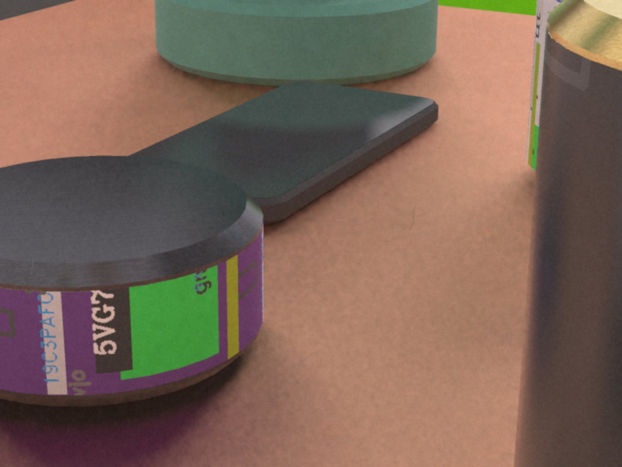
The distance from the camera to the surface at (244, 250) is 30.6cm.
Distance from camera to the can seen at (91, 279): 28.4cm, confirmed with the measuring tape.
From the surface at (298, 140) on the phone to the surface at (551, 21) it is 28.5cm.
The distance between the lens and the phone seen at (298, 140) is 46.3cm.
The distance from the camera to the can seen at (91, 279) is 28.4cm.
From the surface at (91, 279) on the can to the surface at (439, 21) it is 44.7cm.
